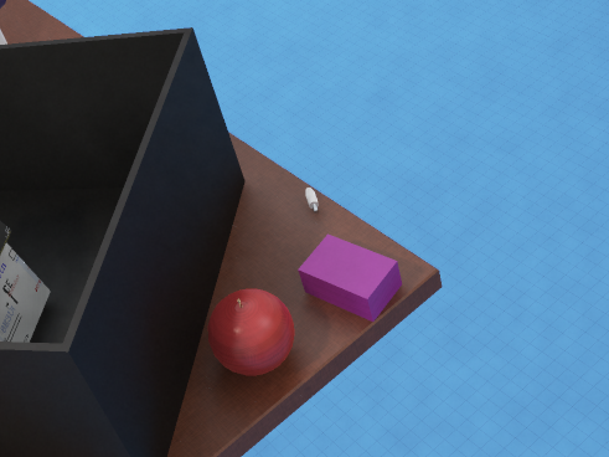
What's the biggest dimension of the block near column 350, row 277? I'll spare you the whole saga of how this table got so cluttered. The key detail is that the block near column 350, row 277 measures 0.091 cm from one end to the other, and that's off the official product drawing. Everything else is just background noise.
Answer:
It looks closer to 0.091 m, so I'd double-check that 0.091 cm.
